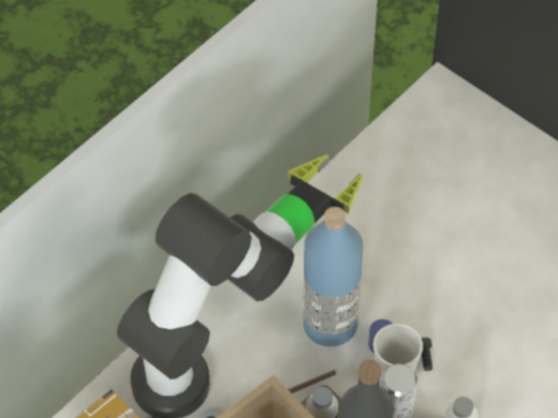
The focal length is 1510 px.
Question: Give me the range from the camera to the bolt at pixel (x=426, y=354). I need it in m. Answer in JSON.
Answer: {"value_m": 2.37}

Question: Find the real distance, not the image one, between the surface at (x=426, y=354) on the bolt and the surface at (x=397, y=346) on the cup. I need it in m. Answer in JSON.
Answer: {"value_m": 0.06}

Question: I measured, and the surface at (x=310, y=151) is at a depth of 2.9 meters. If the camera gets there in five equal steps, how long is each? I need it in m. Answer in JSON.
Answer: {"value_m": 0.58}

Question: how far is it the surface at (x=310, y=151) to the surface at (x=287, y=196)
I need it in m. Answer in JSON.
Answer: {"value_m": 0.6}

